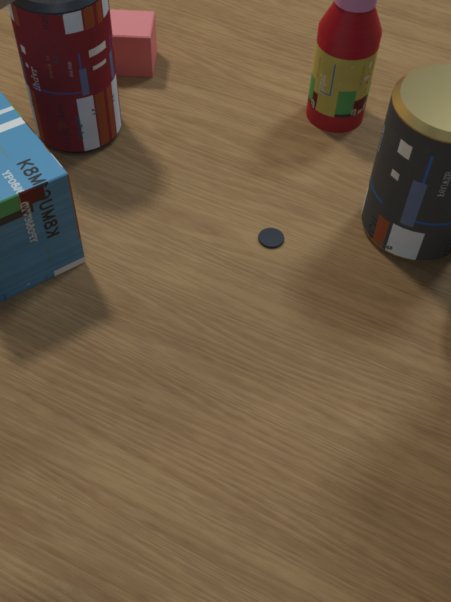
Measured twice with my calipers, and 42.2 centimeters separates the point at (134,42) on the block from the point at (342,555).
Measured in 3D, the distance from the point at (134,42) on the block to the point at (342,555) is 42.2 centimeters.
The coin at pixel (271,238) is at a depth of 50 centimeters.
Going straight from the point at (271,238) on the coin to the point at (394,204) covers 8.8 centimeters.
